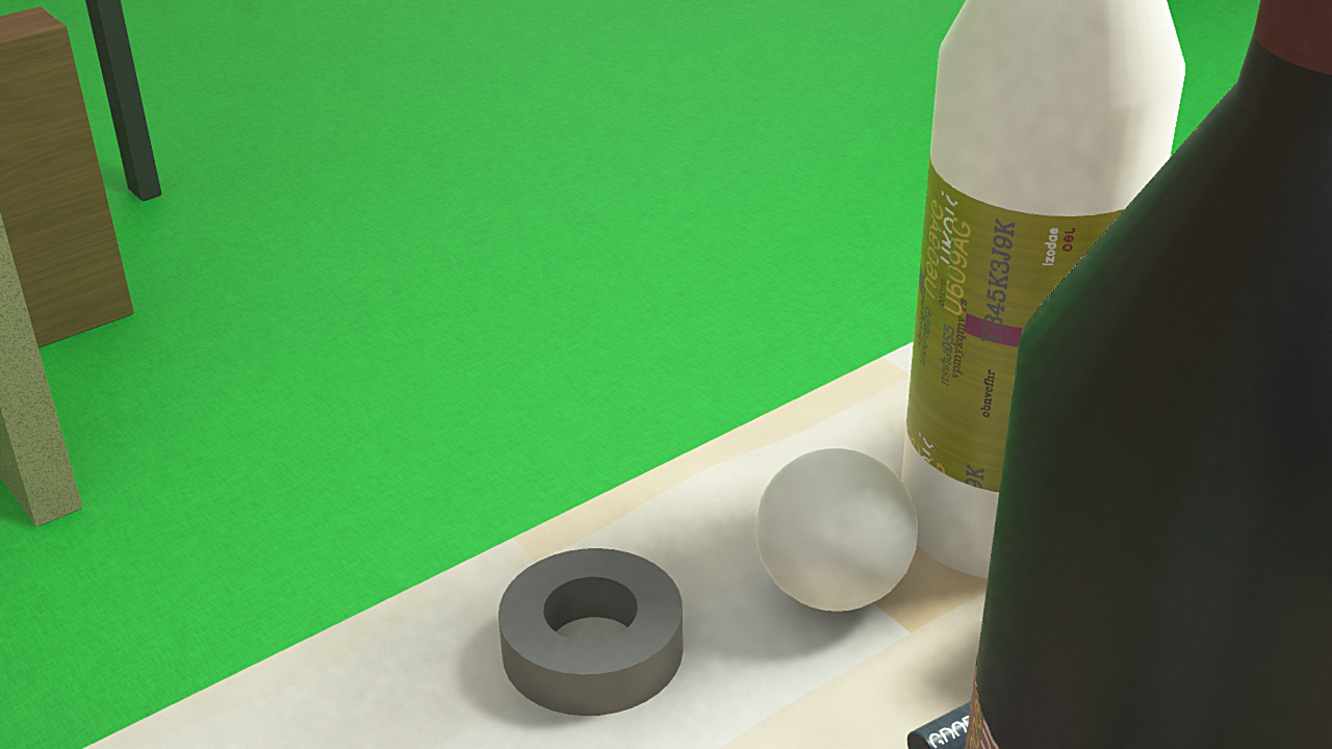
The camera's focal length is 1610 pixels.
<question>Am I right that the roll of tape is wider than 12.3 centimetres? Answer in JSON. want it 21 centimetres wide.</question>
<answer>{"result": false}</answer>
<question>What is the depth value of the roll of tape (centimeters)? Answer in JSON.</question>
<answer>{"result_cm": 52.4}</answer>
